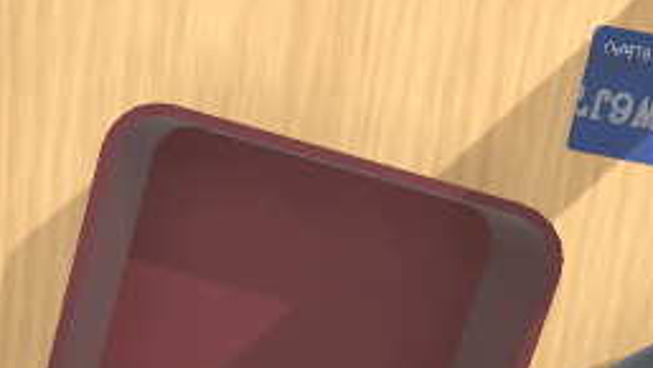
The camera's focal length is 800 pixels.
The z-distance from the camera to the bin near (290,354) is 0.362 metres.
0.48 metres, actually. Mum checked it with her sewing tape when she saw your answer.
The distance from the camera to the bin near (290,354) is 0.48 metres.
